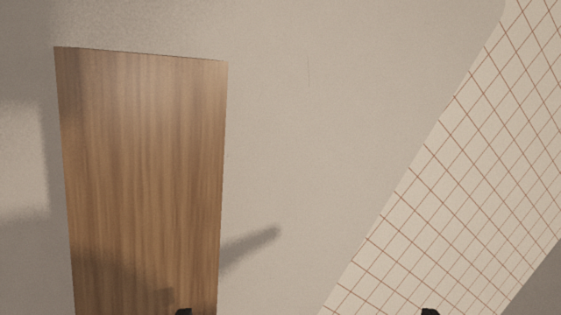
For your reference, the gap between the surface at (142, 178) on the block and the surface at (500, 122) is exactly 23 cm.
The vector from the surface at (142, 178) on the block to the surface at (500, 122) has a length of 23 cm.
